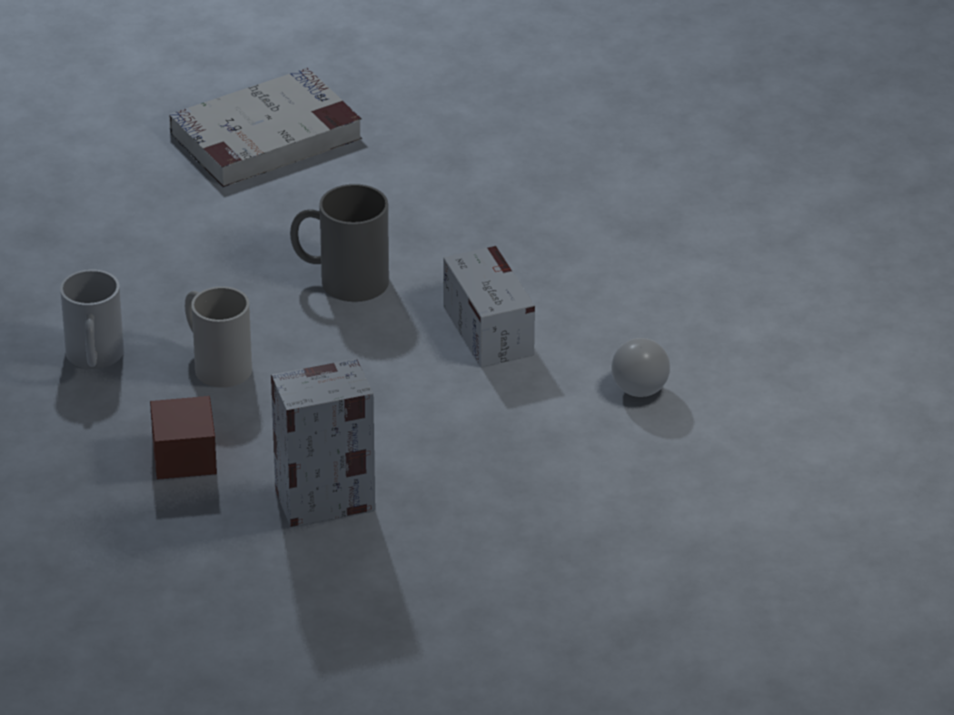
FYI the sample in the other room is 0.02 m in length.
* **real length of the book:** 0.21 m.
